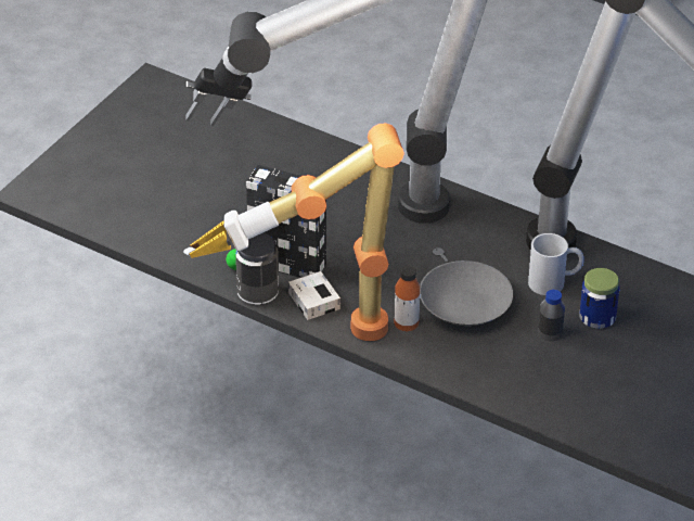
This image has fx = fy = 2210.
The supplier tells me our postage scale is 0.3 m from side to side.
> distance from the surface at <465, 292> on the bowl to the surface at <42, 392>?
1.27 m.
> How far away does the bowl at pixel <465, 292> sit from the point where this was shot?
4.39 m.
